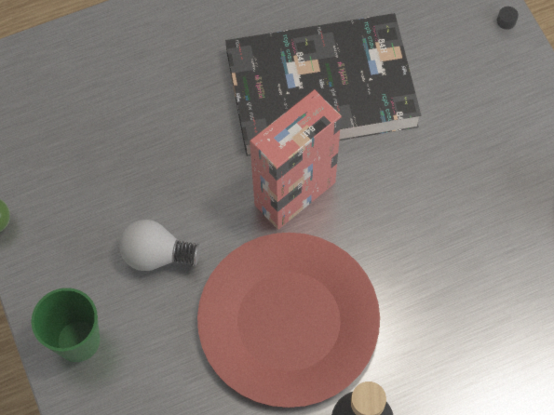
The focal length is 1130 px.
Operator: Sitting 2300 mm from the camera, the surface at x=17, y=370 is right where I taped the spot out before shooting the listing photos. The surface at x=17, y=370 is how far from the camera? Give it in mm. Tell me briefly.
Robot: The depth is 2300 mm.
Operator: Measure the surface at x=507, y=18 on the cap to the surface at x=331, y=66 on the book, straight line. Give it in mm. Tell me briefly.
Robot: I get 257 mm.
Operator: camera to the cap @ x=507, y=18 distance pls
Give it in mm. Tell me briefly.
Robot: Depth: 1533 mm.
